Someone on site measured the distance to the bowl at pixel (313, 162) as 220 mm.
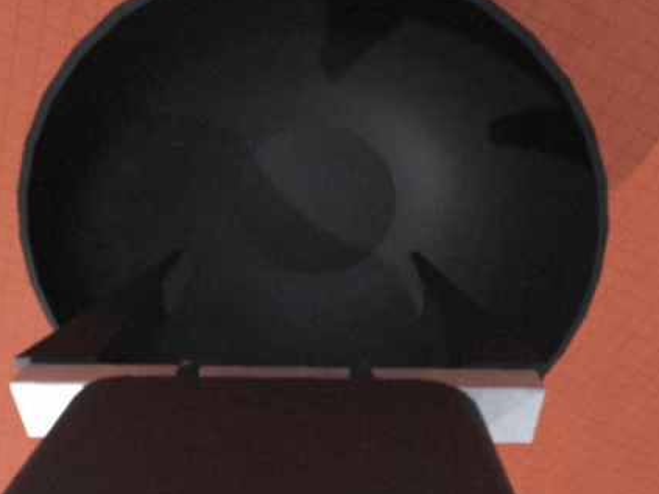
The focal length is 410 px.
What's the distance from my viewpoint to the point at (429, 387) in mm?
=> 85
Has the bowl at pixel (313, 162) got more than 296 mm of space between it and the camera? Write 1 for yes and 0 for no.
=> 0
